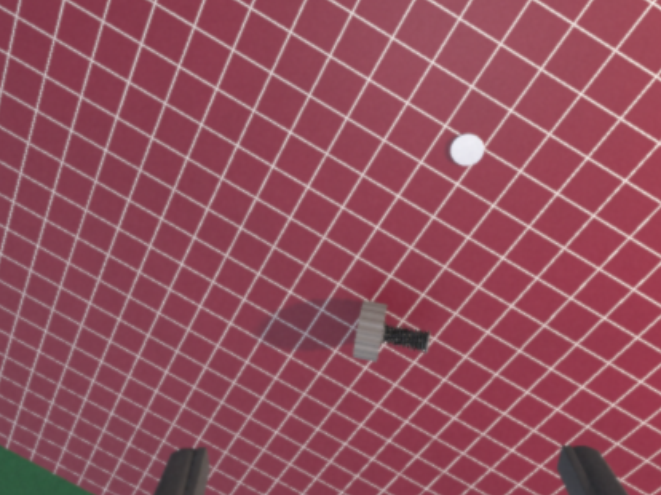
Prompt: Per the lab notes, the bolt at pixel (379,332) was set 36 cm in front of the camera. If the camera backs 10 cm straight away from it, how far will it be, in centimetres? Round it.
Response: 46

